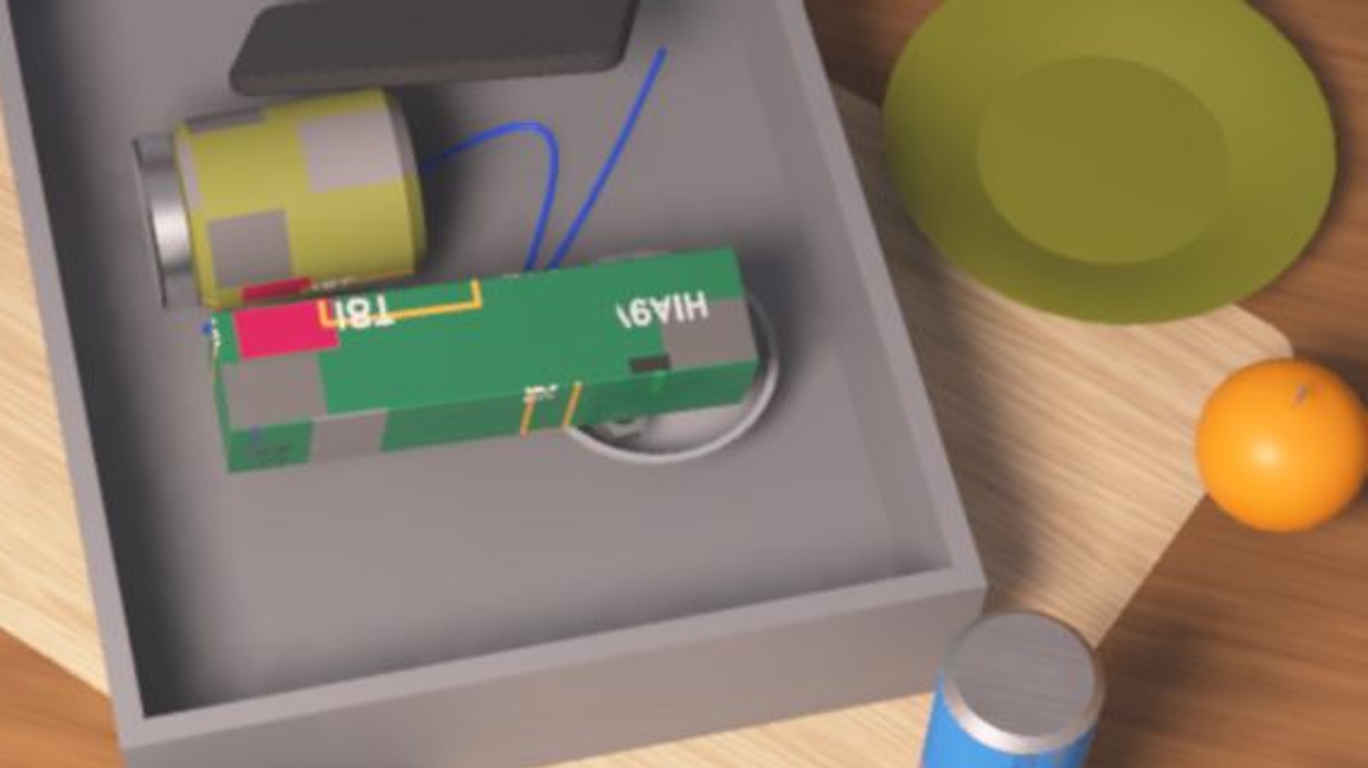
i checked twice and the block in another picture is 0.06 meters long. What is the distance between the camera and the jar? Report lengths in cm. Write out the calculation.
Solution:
Real span ≈ 10.0 cm
Edges: (146, 225), (416, 178)
Apparent span = √((416 - 146)² + (225 - 178)²) = 274 px
Focal length ≈ 3800 px
Depth = focal length · real span / apparent span = 3800 · 10.0 / 274 = 138.7 cm
